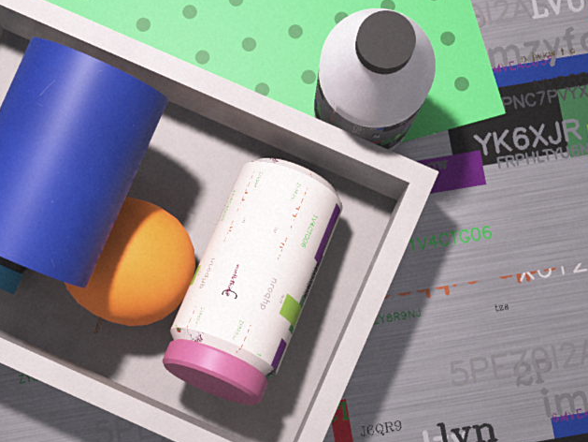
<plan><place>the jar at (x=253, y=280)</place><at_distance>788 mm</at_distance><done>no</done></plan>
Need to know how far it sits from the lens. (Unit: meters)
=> 0.701
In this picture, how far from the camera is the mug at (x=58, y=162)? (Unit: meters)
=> 0.634
